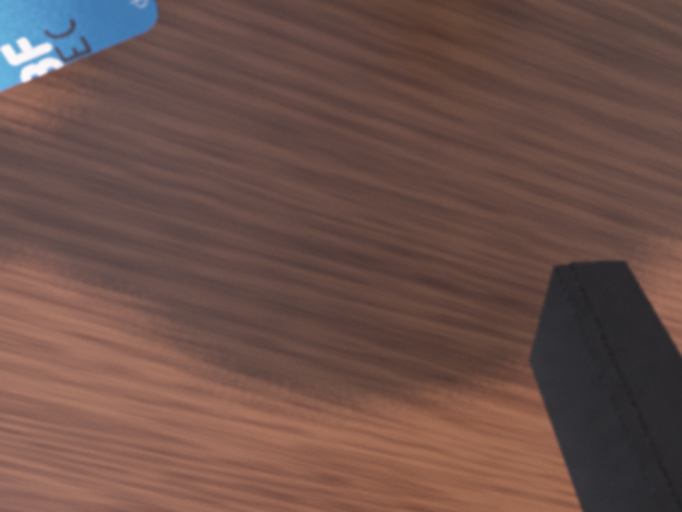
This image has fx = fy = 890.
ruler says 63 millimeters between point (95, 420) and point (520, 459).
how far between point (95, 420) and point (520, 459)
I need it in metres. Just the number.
0.063
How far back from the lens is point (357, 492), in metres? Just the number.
0.141
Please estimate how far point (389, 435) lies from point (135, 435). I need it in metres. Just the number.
0.036
